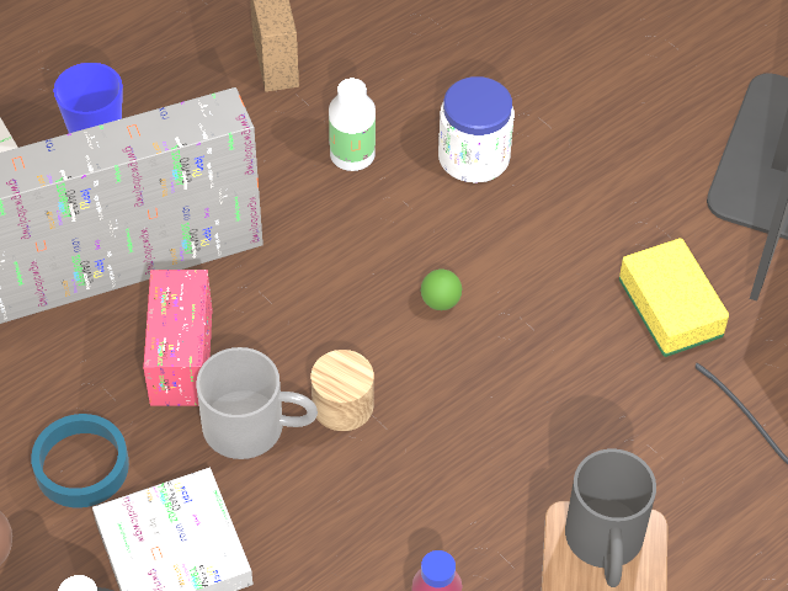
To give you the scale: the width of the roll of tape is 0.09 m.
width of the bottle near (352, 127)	0.05 m.
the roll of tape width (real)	0.09 m.
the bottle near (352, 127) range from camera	2 m.
